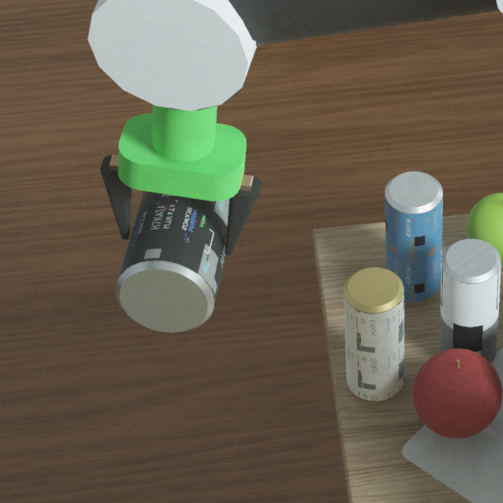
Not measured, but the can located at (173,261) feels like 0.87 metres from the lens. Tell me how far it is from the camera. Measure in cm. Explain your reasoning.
Actual size: about 7.3 cm
Endpoints: (126, 248), (222, 271)
Size in pixels = sqrt((222 - 126)^2 + (271 - 248)^2) = 99 px
Focal length: about 2170 px
Distance from the camera = focal length * actual size / size in pixels = 2170 * 7.3 / 99 = 160.0 cm
